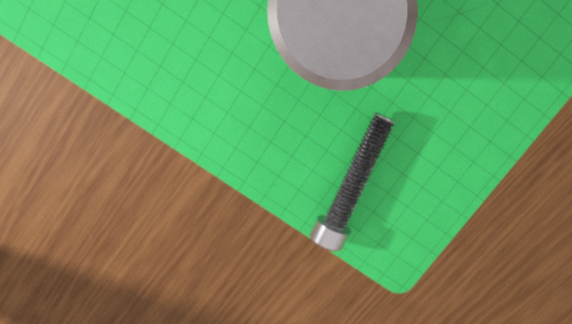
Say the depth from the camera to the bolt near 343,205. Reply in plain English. It's 29.6 centimeters away.
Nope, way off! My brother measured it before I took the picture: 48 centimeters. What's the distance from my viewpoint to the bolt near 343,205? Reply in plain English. Depth: 48 centimeters.
